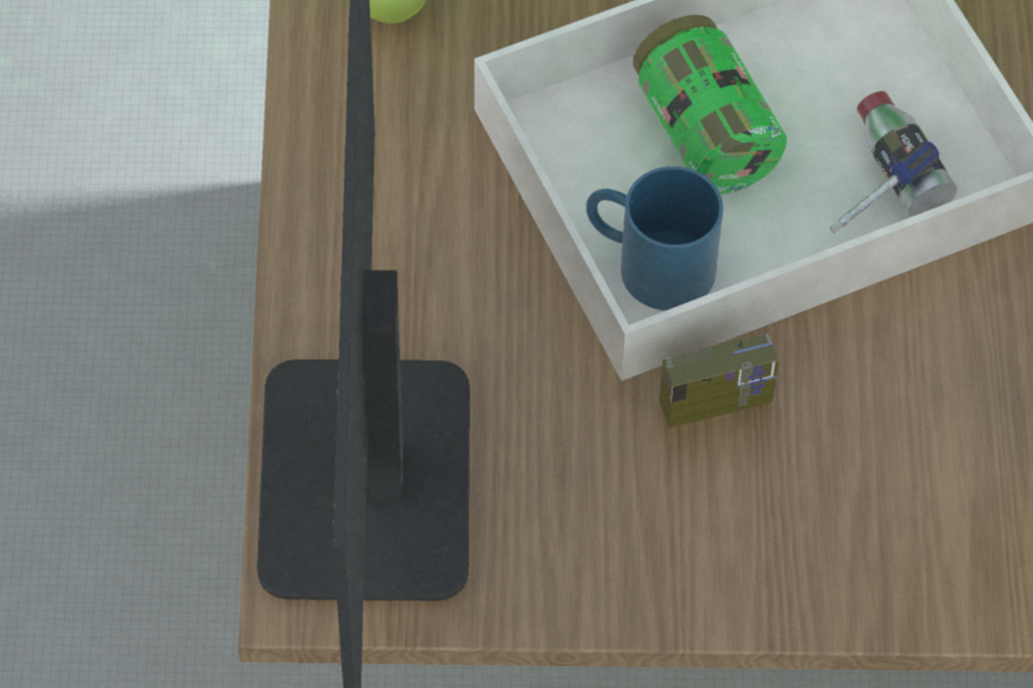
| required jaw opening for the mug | 9cm |
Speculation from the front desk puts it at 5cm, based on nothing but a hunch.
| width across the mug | 9cm |
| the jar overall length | 16cm |
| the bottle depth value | 292cm |
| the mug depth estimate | 293cm |
